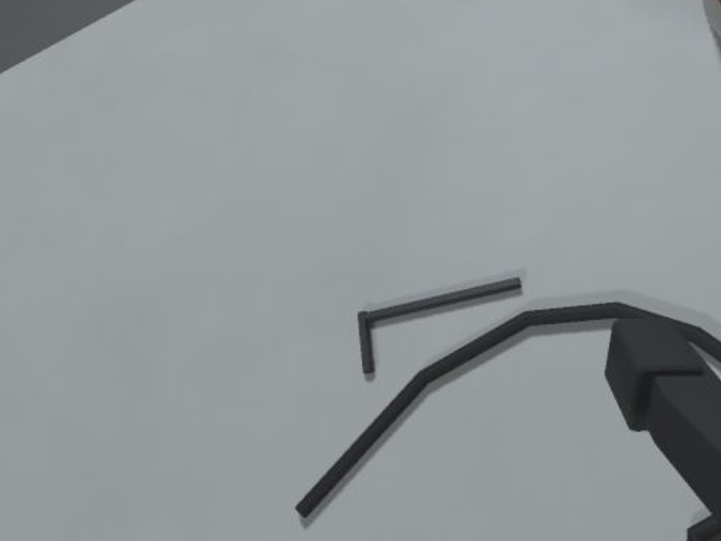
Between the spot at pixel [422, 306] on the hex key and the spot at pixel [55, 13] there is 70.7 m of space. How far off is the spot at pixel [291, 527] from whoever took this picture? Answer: 9 in
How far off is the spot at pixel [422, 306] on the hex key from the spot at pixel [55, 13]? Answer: About 70.7 in, going by the photo. Is 70.7 m a typo?
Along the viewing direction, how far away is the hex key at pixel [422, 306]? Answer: 9.2 in
